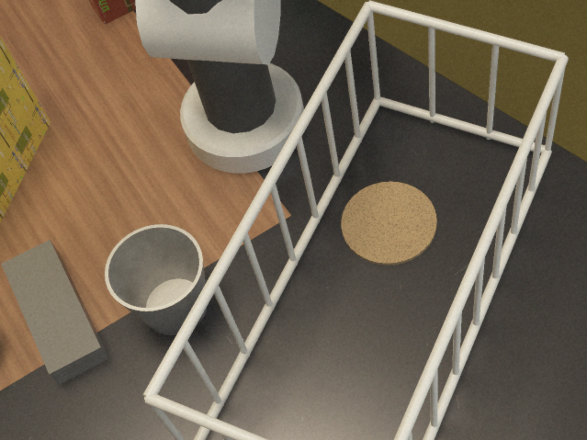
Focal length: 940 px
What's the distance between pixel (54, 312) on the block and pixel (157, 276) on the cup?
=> 9.6 centimetres
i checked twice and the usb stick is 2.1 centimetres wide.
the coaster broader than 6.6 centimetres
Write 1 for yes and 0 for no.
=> 1
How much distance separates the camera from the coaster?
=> 88.6 centimetres
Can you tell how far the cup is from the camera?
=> 86.2 centimetres
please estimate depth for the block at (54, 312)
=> 84 centimetres
